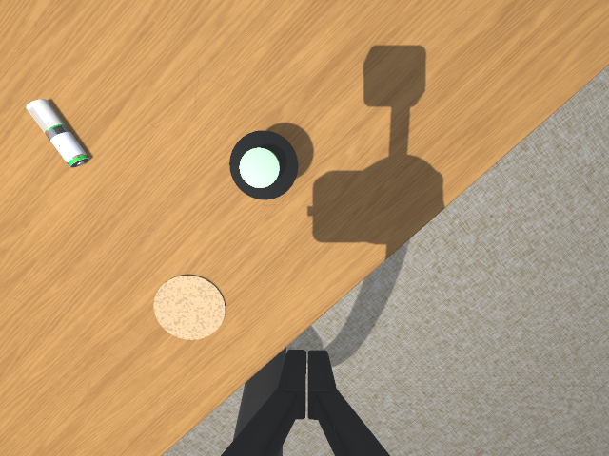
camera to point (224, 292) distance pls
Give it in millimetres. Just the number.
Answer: 408
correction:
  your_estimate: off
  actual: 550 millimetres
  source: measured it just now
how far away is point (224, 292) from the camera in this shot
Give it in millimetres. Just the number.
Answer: 550
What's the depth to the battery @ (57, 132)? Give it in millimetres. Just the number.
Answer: 459
